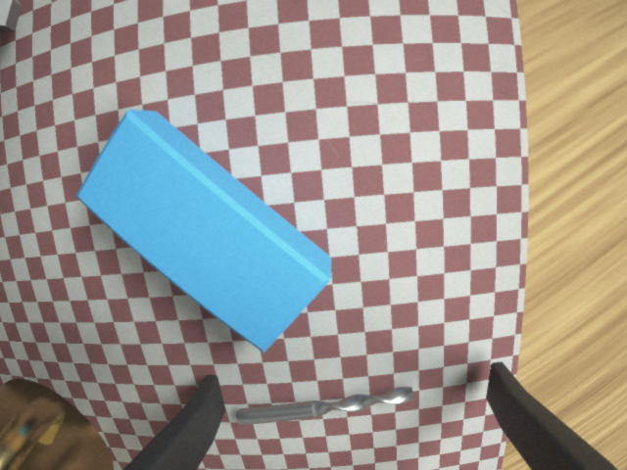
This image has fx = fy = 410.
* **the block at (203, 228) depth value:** 9.6 cm
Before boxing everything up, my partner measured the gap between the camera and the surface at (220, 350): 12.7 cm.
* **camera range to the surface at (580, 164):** 10.8 cm
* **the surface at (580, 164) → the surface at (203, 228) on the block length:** 11.2 cm
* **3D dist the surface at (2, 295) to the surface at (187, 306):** 8.3 cm
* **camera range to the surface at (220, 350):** 12.7 cm
